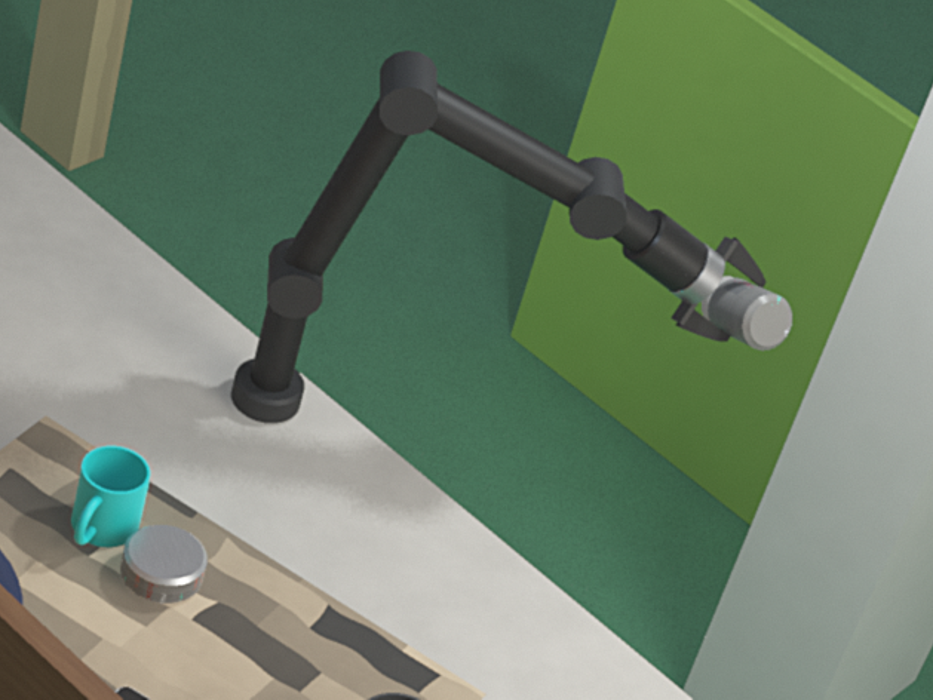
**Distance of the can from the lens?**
Estimated at 9.2 ft.

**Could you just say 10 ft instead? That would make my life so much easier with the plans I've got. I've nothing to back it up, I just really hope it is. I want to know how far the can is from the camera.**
The can sits about 9.2 ft away.

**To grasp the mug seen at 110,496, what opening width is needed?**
The mug seen at 110,496: about 0.2 ft.

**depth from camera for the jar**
It's roughly 9.7 ft from the lens.

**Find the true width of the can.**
It's about 0.3 ft across.

